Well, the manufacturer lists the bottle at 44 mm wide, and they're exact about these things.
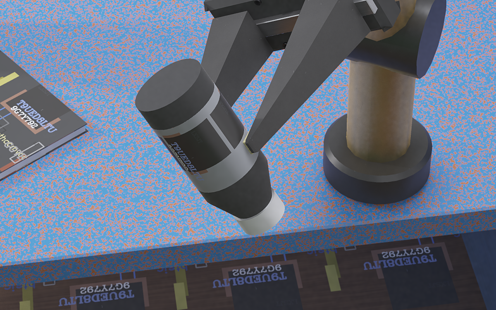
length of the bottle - 118 mm
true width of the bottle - 44 mm
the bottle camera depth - 795 mm
